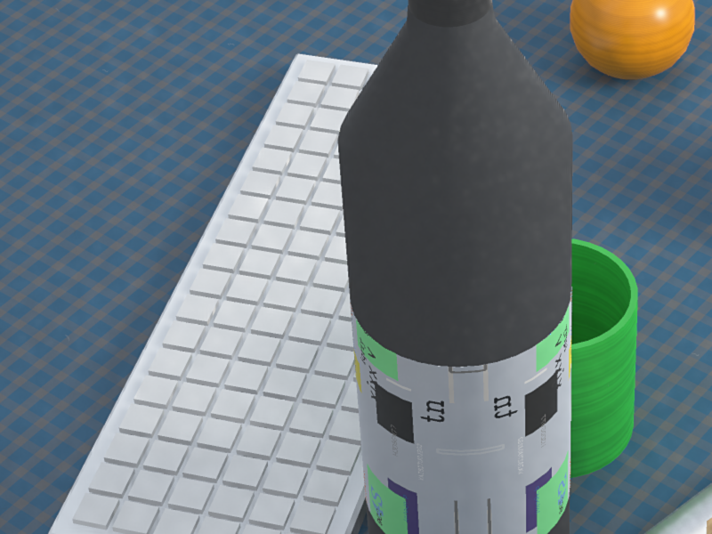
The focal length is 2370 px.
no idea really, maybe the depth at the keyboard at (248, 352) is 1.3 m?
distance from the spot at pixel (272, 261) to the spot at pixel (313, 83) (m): 0.144
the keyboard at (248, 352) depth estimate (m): 1.117
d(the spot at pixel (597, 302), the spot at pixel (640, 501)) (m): 0.093
